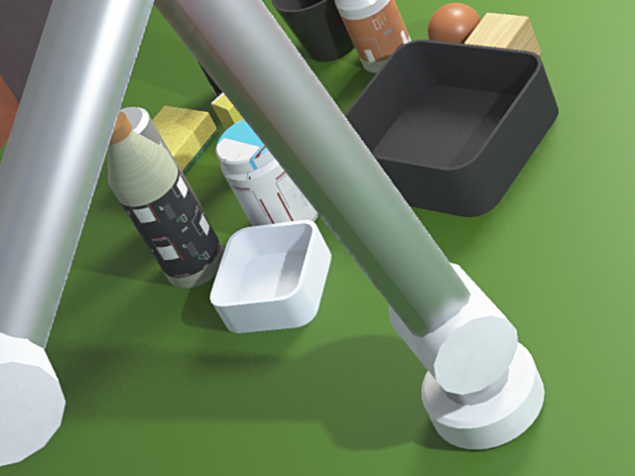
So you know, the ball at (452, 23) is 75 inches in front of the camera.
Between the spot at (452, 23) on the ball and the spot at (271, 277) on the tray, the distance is 15.8 inches.
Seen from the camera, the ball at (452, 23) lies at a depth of 75 inches.
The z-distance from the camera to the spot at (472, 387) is 56.8 inches.
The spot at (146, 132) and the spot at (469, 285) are 20.9 inches apart.
